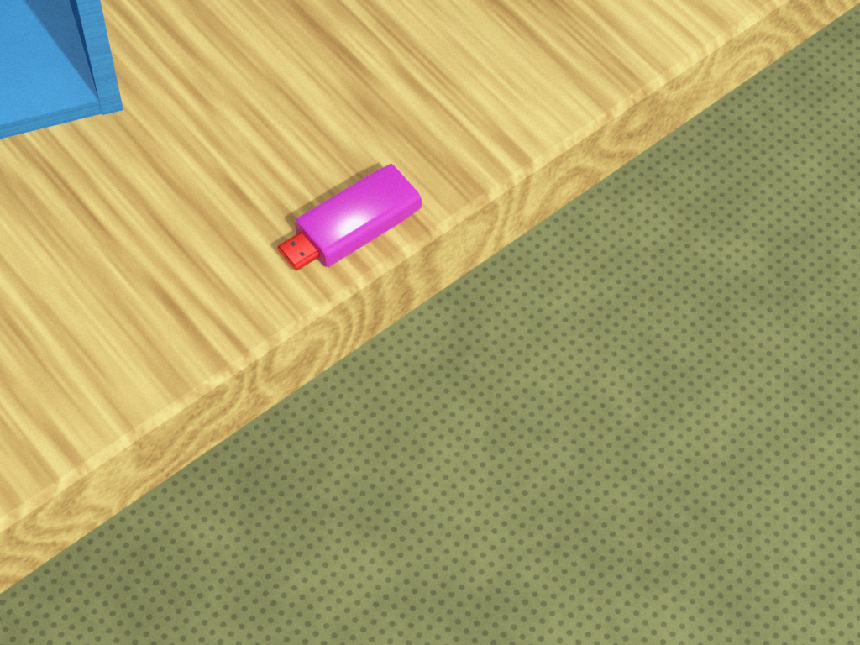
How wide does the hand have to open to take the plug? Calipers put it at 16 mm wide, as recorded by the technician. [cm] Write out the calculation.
Actual size ≈ 1.6 cm, as given
So the width is 1.6 cm.
